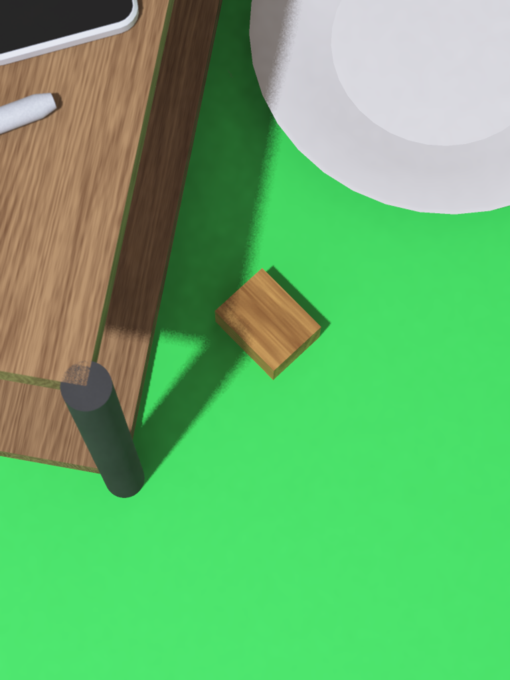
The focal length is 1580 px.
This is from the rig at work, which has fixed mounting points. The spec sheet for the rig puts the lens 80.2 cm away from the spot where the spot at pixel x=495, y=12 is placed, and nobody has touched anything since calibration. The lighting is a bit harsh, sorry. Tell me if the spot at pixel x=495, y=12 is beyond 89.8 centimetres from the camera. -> No
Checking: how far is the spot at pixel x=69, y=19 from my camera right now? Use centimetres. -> 59.6 centimetres
